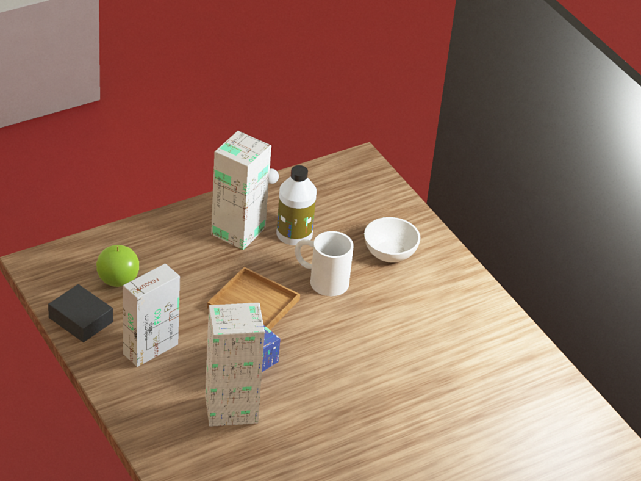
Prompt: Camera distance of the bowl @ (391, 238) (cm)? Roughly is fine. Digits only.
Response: 322

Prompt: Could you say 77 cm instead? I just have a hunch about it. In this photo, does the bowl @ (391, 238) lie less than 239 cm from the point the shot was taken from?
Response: nope

